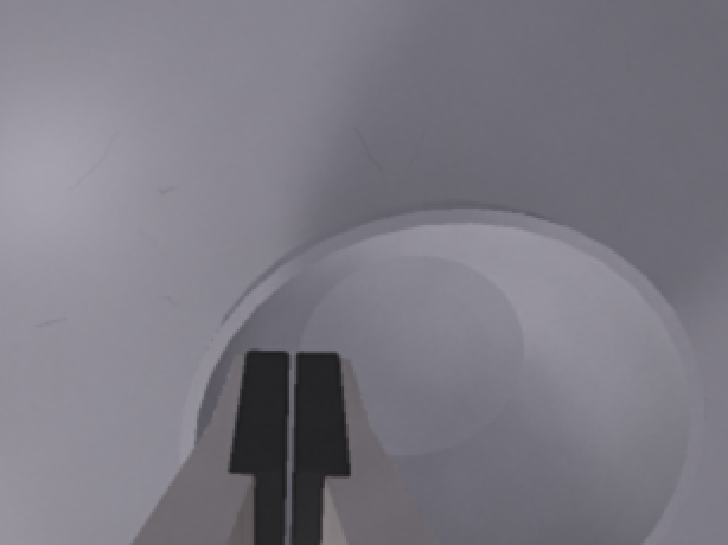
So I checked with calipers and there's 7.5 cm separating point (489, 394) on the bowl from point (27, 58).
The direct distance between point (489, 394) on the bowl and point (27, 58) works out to 7.5 cm.
